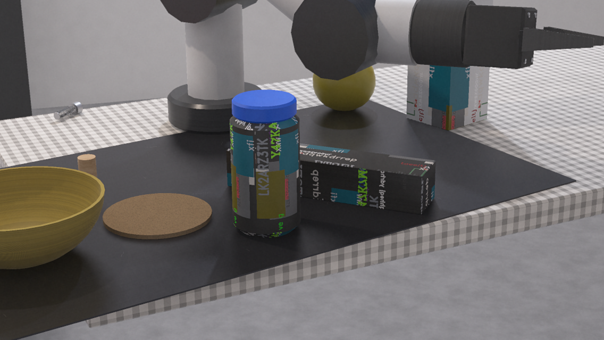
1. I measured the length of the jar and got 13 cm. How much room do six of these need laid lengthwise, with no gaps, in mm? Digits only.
780
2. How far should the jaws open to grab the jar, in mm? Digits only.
60
